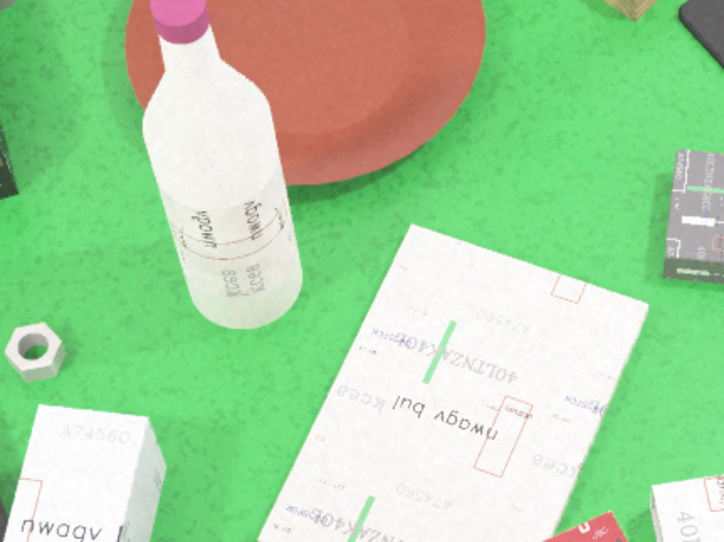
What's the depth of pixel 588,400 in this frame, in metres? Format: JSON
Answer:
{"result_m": 1.39}
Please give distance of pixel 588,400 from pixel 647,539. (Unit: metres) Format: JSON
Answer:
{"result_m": 0.1}
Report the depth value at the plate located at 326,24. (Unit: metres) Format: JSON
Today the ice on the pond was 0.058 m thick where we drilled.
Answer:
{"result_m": 1.57}
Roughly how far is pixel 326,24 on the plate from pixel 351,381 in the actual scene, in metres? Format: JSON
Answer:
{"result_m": 0.29}
